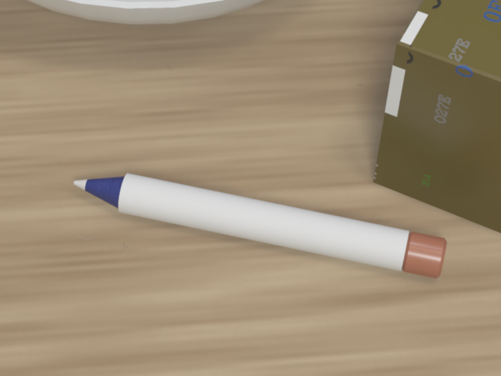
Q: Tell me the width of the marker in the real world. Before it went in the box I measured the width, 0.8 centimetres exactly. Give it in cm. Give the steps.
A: Physical size = 0.8 cm (given)
There's nothing to calculate: the width is 0.8 cm.
